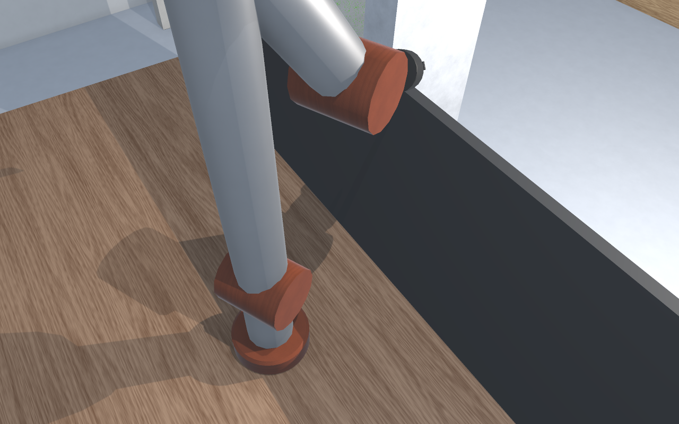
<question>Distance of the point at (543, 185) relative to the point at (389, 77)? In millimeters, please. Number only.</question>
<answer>1841</answer>
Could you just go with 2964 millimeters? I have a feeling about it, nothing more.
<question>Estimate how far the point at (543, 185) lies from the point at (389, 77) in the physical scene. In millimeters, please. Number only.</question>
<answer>1841</answer>
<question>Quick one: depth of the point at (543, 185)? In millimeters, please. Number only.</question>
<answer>2167</answer>
